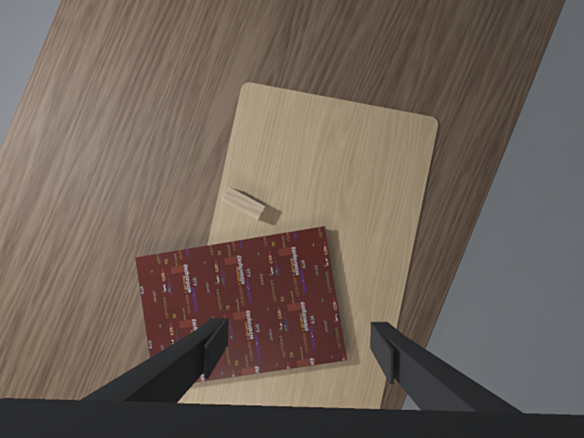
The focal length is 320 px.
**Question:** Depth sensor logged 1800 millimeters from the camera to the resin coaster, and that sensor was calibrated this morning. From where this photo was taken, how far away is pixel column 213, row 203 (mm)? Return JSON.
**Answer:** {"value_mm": 377}

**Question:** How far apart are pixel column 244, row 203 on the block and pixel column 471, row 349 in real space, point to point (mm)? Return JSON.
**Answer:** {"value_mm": 1108}

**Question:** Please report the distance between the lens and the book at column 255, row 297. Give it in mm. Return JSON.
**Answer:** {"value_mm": 360}

